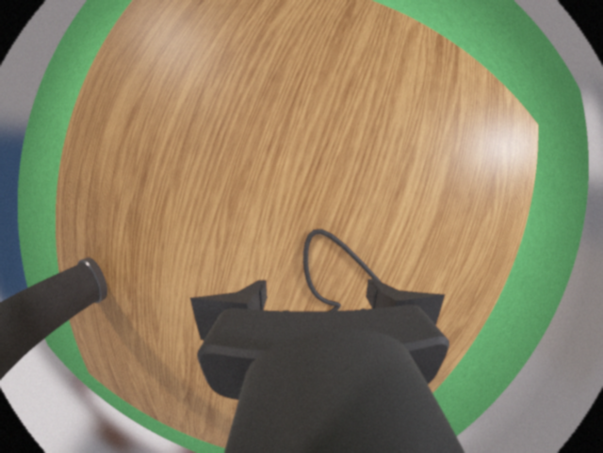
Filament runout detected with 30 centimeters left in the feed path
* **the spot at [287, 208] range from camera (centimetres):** 24.2
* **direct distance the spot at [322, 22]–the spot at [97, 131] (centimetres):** 40
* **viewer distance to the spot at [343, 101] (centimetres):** 22
